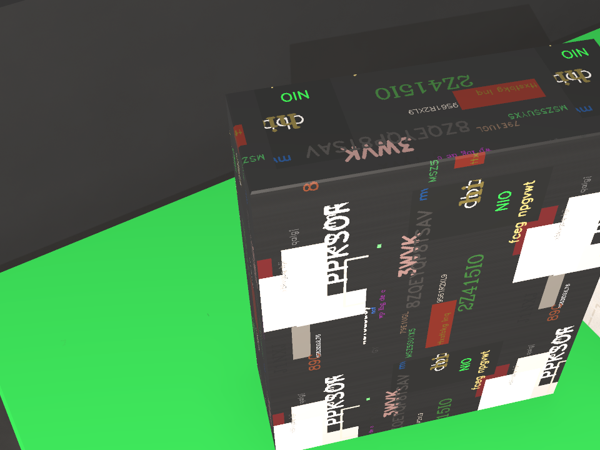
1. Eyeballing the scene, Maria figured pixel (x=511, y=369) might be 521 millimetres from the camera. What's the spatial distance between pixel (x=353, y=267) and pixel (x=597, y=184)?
I get 106 millimetres.
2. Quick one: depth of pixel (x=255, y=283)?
About 350 millimetres.
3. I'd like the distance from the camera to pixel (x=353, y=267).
Pixel (x=353, y=267) sits about 335 millimetres away.
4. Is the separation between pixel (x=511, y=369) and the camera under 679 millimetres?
yes
